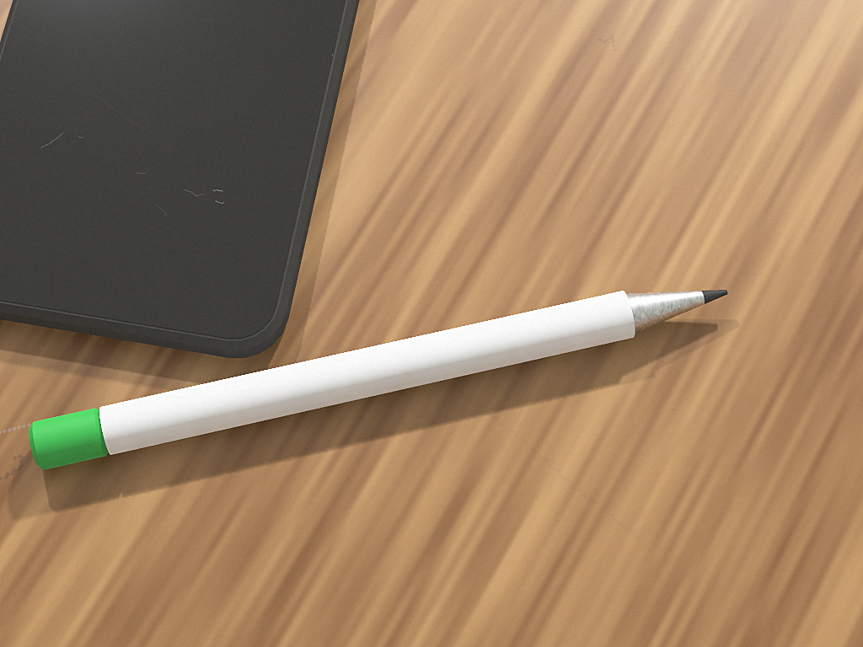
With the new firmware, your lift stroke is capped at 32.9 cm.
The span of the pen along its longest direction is 14.7 cm.
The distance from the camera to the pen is 34.1 cm.
